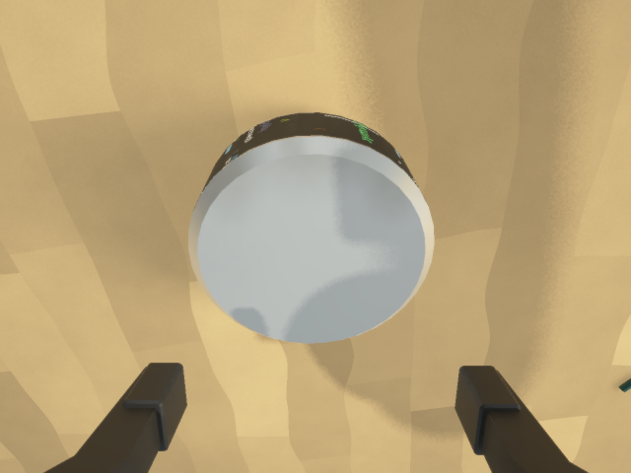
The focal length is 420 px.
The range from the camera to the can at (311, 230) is 13.7 centimeters.
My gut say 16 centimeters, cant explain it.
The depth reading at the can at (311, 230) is 13.7 centimeters.
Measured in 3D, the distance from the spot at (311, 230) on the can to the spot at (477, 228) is 8.2 centimeters.
